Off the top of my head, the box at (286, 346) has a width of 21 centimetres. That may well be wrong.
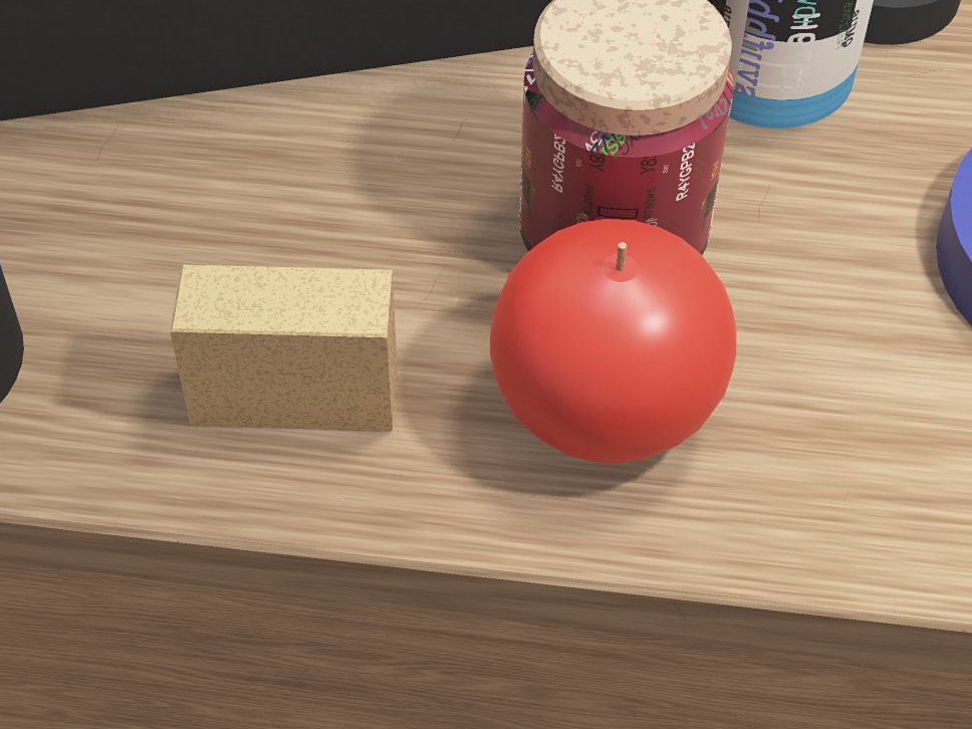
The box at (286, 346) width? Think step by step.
Distance: about 55.8 cm
Edge pixels: (172, 344), (395, 350)
Apparent size = sqrt((395 - 172)^2 + (350 - 344)^2) = 223 px
Focal length: about 1790 px
True size = distance * apparent size / focal length = 55.8 * 223 / 1790 = 7.0 cm
